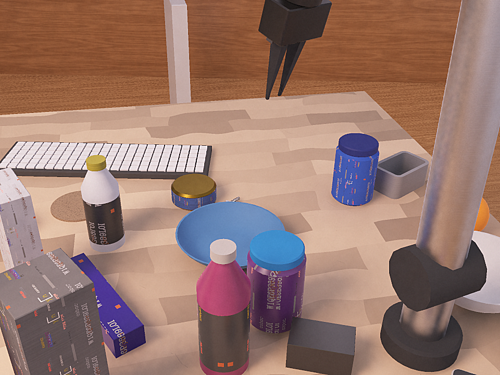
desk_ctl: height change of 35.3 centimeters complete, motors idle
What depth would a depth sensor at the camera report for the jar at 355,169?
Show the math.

True size ≈ 13.5 cm
Endpoints: (350, 205), (359, 133)
Size in pixels = √((359 − 350)² + (205 − 133)²) = 73 px
Focal length ≈ 550 px
Depth = focal length × true size / size in pixels = 550 × 13.5 / 73 = 101.7 cm
